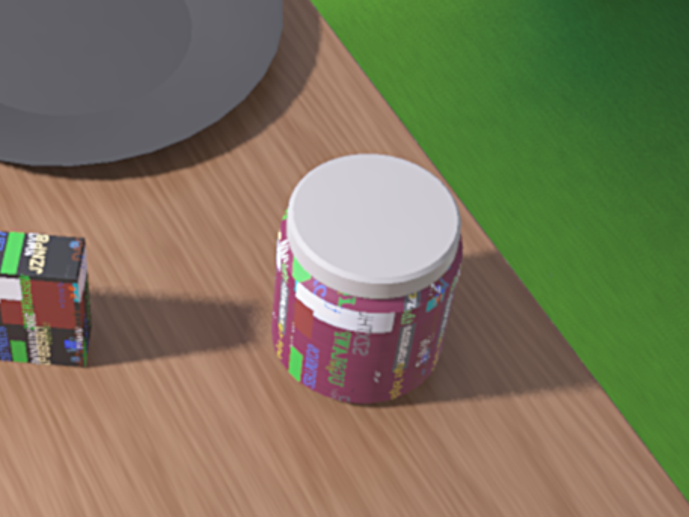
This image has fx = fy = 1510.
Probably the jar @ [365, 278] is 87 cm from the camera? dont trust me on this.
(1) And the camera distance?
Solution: approx. 69.8 cm
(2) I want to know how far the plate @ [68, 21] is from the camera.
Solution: approx. 93.3 cm
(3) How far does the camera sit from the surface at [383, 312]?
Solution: approx. 71 cm
